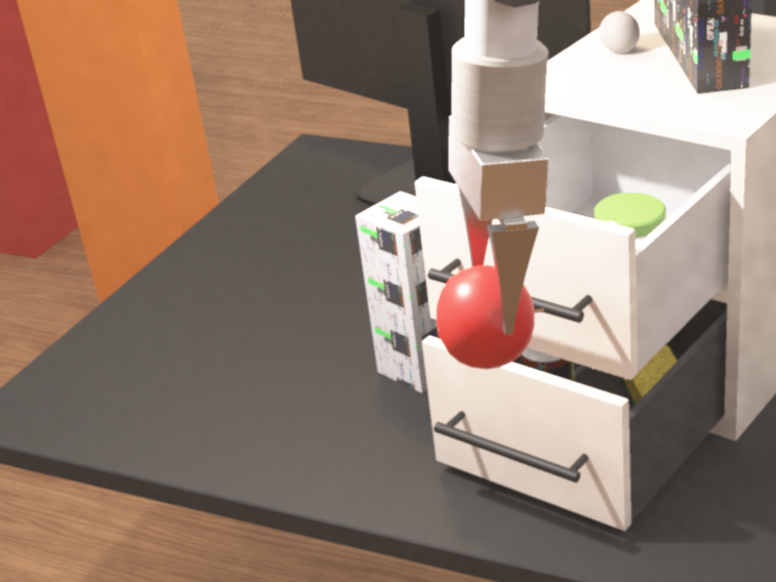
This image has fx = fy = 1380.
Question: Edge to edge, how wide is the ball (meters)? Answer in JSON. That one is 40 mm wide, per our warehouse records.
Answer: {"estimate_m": 0.04}

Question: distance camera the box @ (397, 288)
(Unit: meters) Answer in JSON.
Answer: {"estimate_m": 1.5}

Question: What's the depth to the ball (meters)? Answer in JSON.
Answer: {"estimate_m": 1.42}

